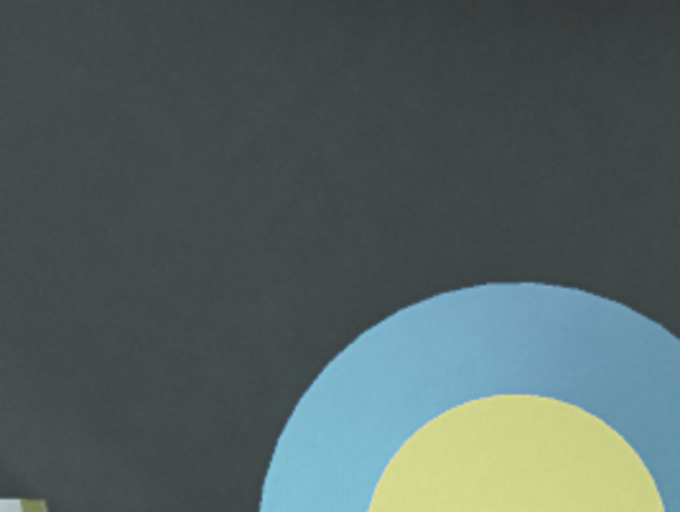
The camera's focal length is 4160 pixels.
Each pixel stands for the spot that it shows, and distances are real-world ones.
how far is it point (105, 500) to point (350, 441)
121 millimeters
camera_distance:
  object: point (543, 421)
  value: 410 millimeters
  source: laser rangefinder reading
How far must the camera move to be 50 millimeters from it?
360 millimeters
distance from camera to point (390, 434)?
434 millimeters
